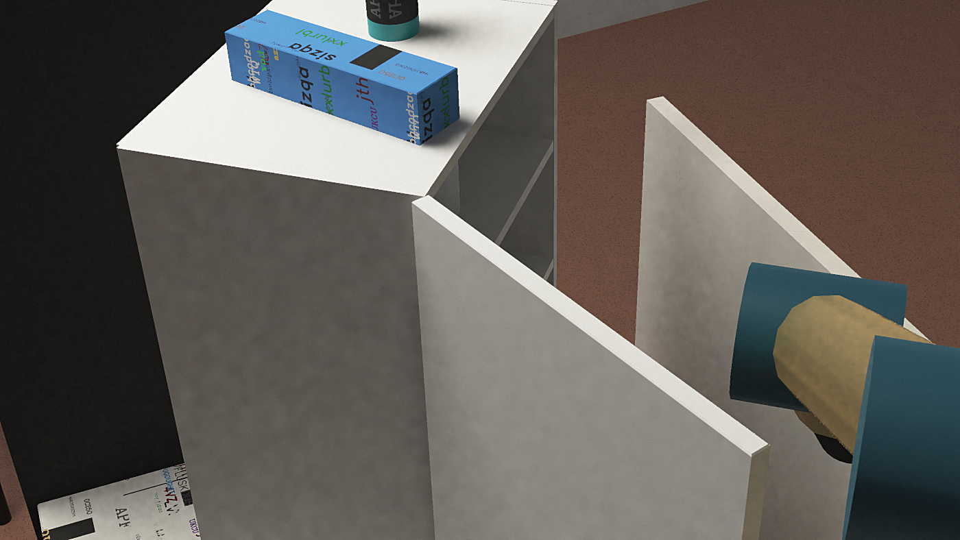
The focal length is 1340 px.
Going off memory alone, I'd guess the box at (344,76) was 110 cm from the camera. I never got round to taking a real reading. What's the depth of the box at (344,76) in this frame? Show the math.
Real size ≈ 6.2 cm
Endpoints: (329, 114), (353, 36)
Size in pixels = √((353 − 329)² + (114 − 36)²) = 82 px
Distance from the camera = focal length × real size ÷ size in pixels = 1340 × 6.2 ÷ 82 = 101.3 cm
